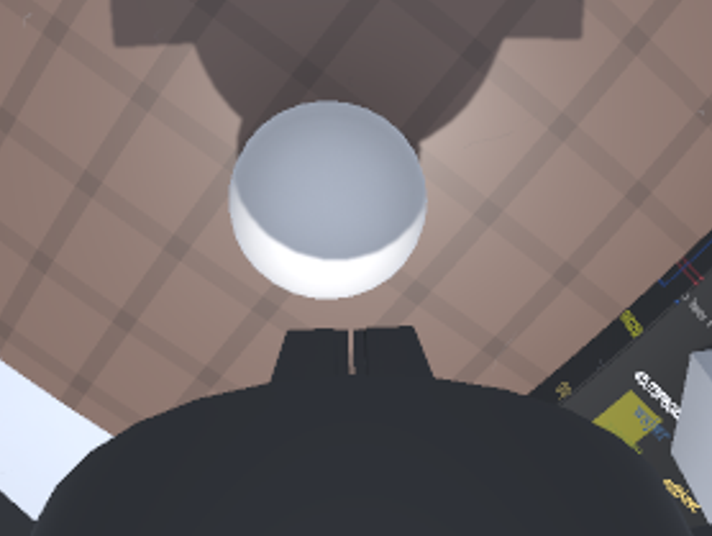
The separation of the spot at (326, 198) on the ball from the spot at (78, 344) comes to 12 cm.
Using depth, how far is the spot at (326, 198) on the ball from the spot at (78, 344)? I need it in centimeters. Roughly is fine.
12 cm
